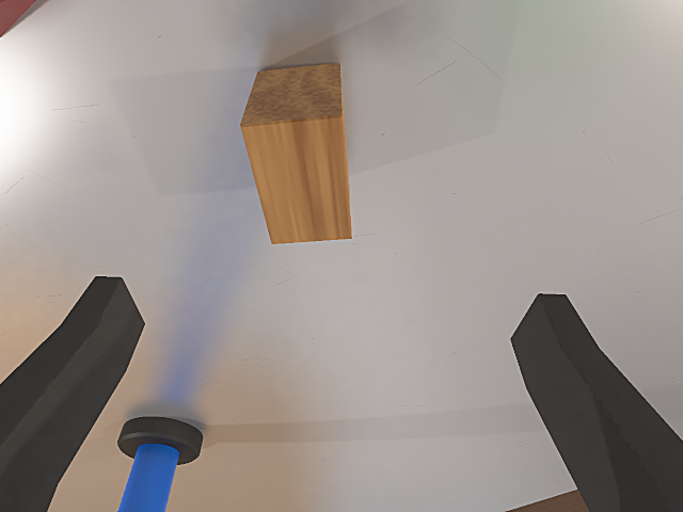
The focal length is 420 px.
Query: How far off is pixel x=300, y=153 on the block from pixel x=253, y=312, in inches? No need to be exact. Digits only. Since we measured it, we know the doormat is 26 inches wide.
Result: 7
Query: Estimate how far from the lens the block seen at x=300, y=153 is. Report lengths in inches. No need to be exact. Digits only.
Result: 6
